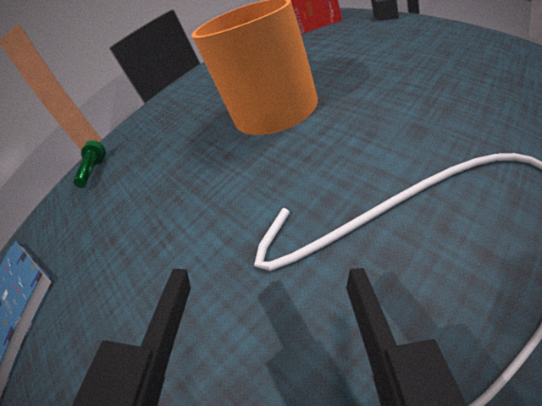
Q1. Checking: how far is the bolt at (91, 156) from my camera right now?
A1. 0.271 m

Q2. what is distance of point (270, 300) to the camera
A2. 0.134 m

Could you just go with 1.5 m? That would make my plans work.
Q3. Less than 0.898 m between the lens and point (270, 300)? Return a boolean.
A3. true

